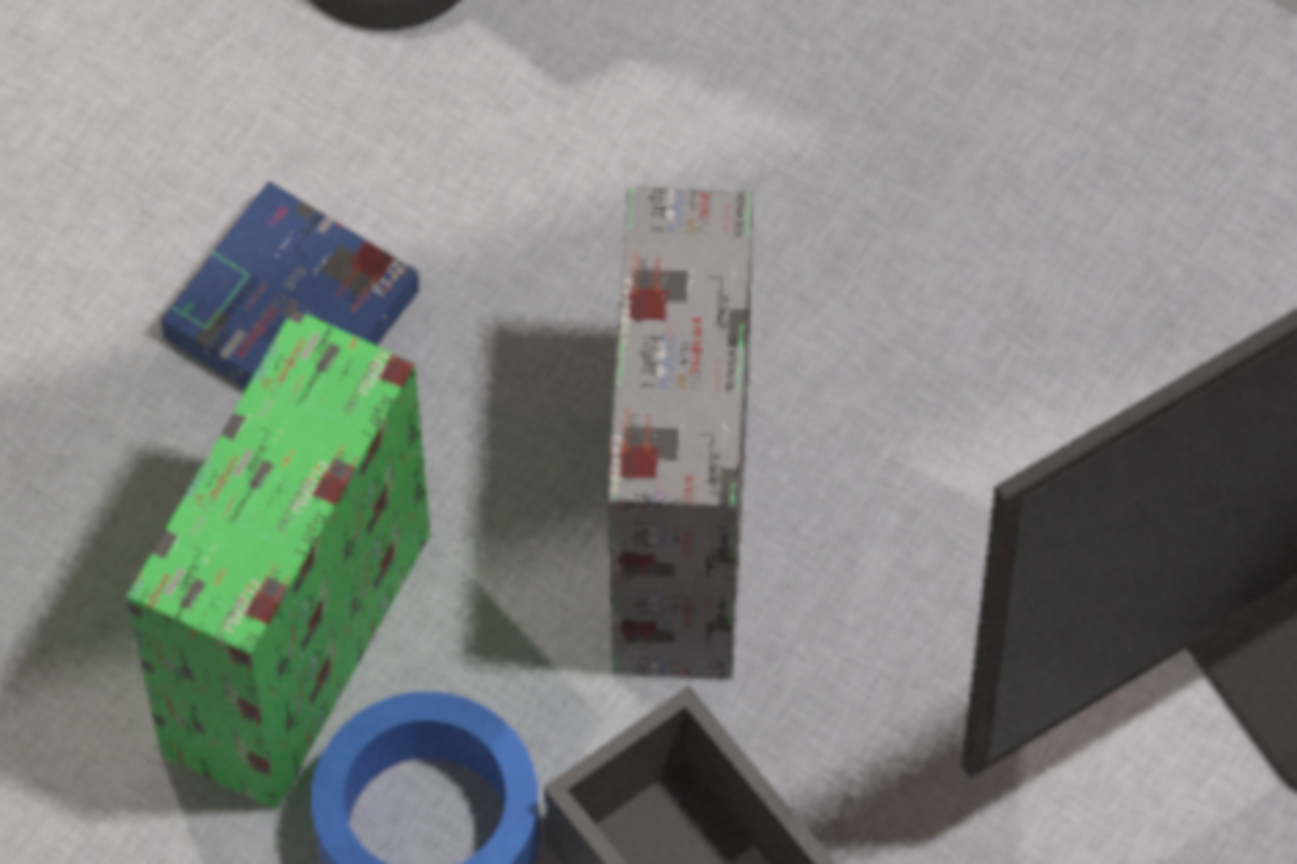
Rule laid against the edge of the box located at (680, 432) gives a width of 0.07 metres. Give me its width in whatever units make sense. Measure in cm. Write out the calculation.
True span: about 7.0 cm, as given
Answer: 7.0 cm
